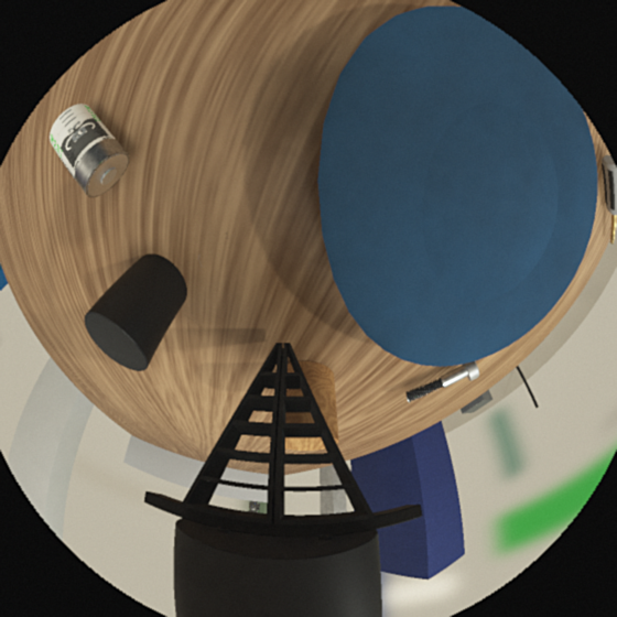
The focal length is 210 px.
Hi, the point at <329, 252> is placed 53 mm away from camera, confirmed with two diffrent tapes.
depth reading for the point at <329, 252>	53 mm
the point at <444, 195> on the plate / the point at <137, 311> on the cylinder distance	104 mm
